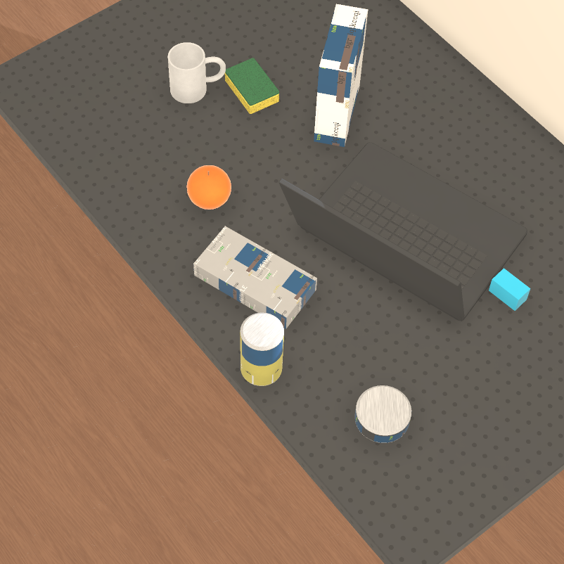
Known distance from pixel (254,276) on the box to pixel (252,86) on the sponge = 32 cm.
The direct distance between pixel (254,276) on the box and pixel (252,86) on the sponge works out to 32 cm.
